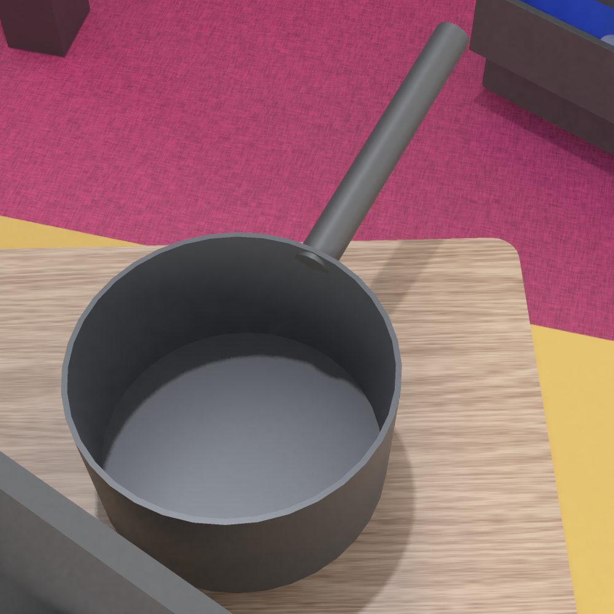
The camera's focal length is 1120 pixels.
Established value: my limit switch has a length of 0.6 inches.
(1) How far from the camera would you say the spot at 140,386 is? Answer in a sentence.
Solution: That's 26 inches.
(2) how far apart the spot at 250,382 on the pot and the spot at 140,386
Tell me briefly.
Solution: Roughly 2.5 inches.
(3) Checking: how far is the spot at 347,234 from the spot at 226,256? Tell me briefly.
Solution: 2.7 inches
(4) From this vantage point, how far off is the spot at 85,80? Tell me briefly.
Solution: Maybe 78.5 inches.
